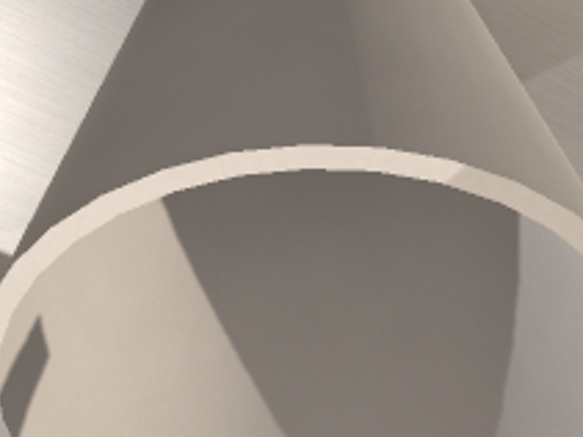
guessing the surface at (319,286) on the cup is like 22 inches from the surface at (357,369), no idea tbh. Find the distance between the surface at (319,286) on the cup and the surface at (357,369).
About 0.7 inches.
